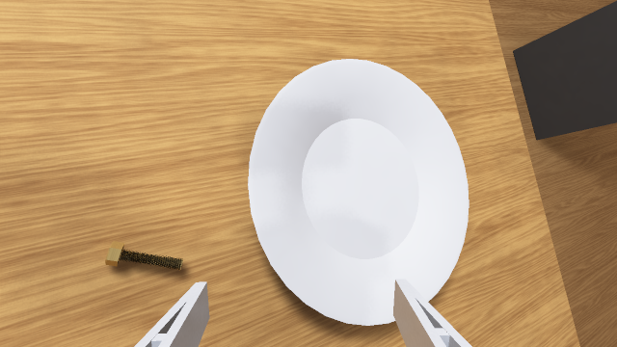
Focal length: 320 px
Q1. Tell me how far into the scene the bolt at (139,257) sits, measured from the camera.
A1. 0.149 metres.

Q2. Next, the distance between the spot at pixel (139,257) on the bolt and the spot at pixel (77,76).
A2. 0.093 metres.

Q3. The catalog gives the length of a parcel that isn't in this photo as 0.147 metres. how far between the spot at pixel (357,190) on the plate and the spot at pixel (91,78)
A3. 0.16 metres.

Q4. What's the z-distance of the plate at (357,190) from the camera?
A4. 0.21 metres.

